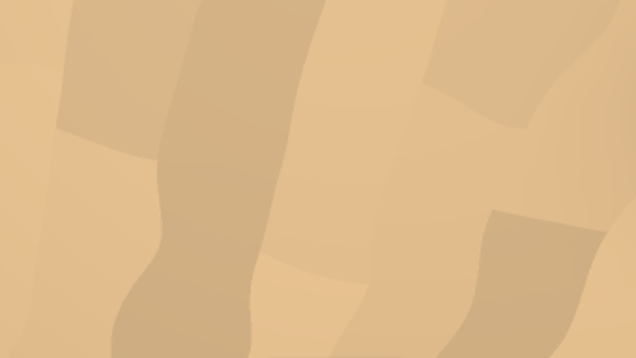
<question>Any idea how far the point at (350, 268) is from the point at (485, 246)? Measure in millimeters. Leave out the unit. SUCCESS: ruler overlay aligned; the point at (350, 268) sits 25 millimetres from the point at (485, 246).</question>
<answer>25</answer>
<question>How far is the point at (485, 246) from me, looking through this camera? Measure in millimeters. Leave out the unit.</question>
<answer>146</answer>
